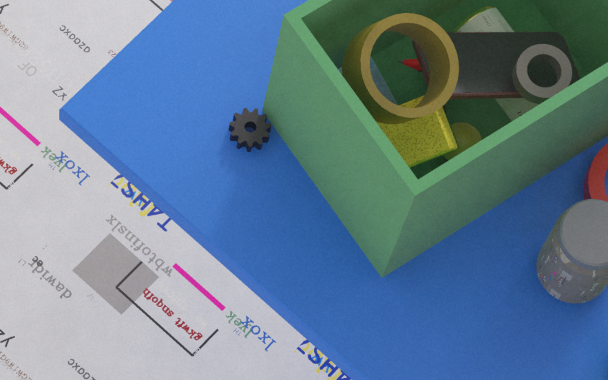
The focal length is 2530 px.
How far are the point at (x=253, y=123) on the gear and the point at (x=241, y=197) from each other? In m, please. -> 0.07 meters.
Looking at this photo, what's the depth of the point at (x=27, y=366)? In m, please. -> 2.96 meters.
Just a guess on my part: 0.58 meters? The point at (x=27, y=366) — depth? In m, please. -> 2.96 meters.
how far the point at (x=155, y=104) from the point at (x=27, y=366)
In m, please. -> 0.65 meters.
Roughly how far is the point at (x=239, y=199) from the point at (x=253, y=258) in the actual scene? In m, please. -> 0.06 meters.
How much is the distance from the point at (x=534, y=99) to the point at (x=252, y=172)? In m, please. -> 0.28 meters.
